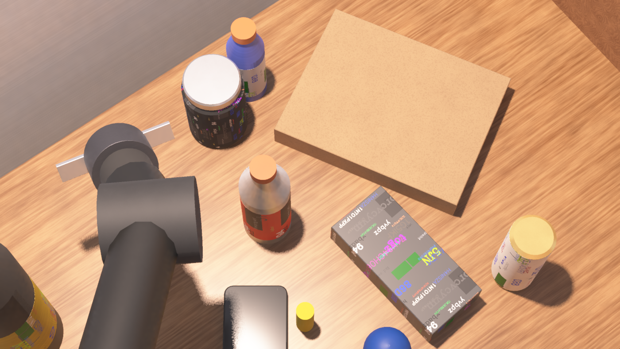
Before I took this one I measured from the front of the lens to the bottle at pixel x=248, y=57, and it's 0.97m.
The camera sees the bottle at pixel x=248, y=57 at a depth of 0.97m.
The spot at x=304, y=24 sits 1.08m from the camera.
